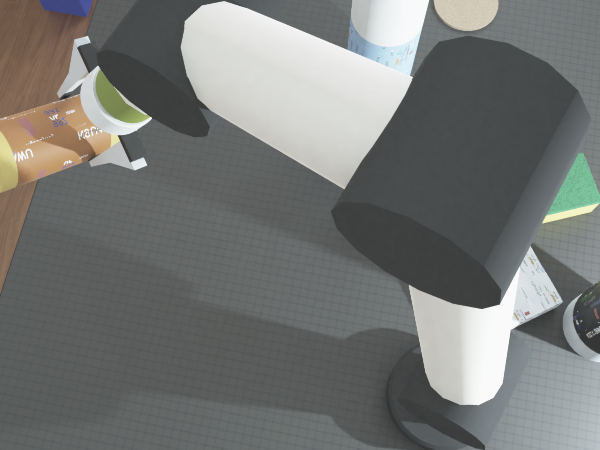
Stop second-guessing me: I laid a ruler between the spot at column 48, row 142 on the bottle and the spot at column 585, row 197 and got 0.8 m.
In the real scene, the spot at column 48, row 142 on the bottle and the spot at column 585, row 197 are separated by 0.8 m, point to point.
